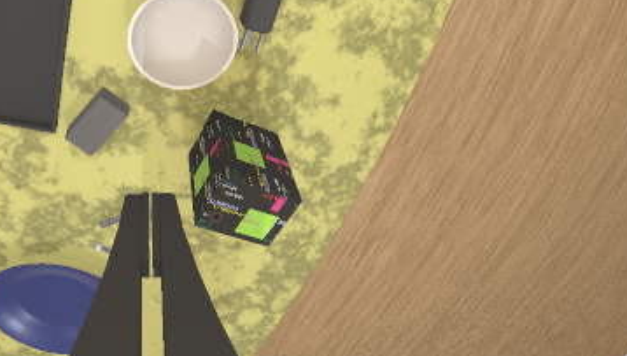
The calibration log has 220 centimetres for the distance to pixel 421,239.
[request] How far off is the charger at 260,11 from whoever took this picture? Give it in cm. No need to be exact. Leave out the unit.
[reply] 43
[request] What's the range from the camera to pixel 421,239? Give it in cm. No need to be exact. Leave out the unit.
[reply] 220
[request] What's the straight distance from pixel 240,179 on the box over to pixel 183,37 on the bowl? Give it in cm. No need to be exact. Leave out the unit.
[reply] 15
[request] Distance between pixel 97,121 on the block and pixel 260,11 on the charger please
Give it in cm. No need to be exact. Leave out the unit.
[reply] 19
